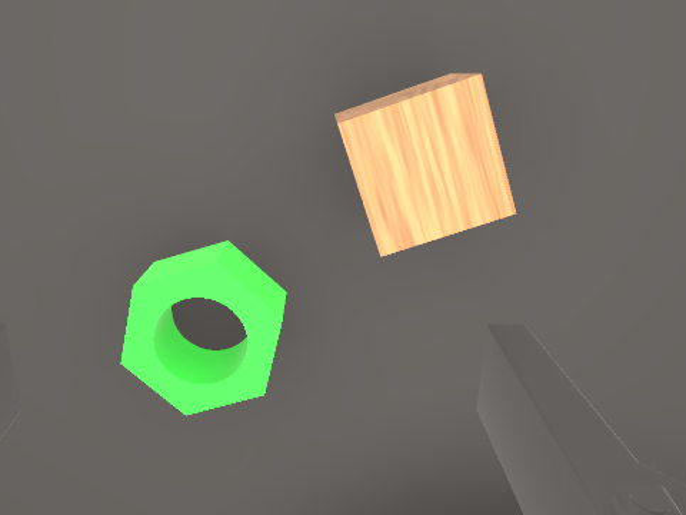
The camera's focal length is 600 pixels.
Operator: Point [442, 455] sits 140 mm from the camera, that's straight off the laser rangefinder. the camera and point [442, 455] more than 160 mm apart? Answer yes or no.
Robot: no
